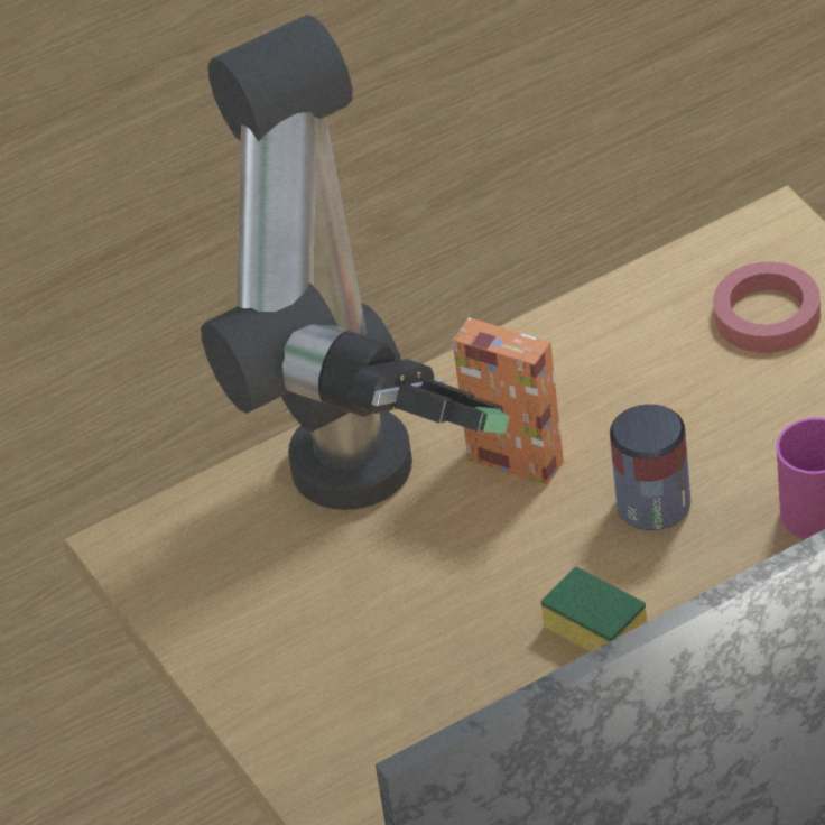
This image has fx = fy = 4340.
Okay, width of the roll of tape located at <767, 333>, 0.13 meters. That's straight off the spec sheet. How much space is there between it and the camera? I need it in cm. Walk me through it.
Physical size ≈ 13.0 cm (your figure)
Edges: (713, 307), (819, 307)
Size in pixels = 819 - 713 = 106 px
Depth = focal length × physical size / size in pixels = 4340 × 13.0 / 106 = 532.3 cm
